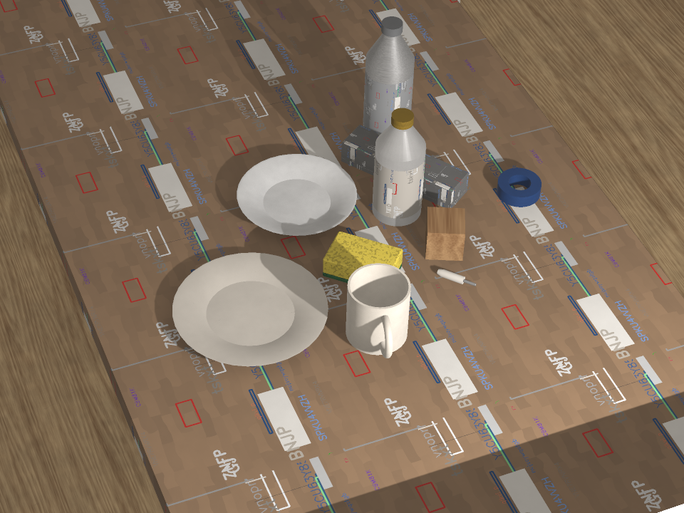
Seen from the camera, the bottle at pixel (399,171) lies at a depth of 220 centimetres.
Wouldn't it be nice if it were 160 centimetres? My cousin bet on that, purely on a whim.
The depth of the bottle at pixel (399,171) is 220 centimetres.
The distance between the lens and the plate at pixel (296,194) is 231 centimetres.
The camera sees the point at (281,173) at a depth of 233 centimetres.
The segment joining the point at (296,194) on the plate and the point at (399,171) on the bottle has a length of 18 centimetres.
